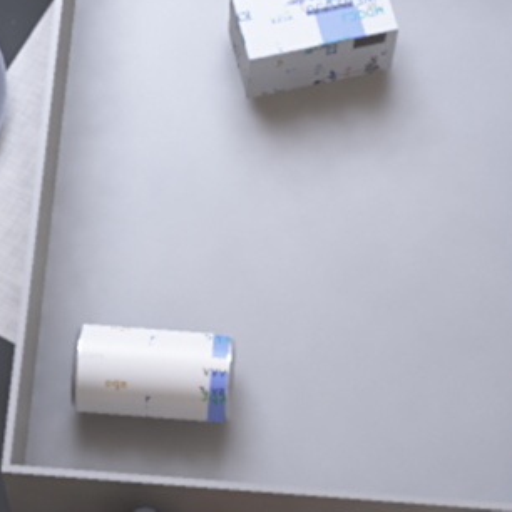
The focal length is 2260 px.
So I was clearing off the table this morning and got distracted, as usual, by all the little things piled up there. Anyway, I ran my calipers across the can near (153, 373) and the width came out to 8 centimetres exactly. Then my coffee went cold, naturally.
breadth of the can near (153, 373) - 8 centimetres.
